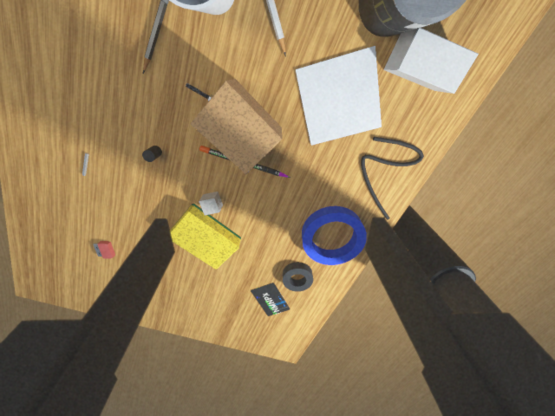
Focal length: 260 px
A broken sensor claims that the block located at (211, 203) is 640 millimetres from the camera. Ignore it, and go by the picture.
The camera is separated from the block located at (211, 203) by 407 millimetres.
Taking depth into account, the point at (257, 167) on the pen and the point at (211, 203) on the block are 92 millimetres apart.
